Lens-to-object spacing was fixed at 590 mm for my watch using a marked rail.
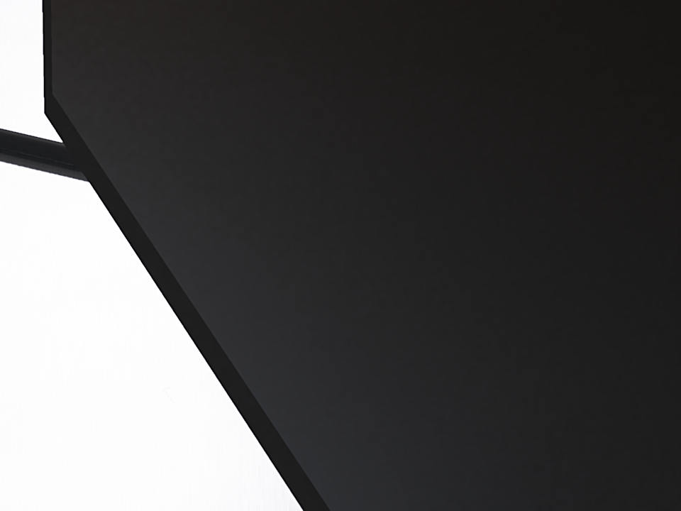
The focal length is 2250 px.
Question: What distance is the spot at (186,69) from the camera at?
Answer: 475 mm

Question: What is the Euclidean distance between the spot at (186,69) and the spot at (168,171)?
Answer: 32 mm

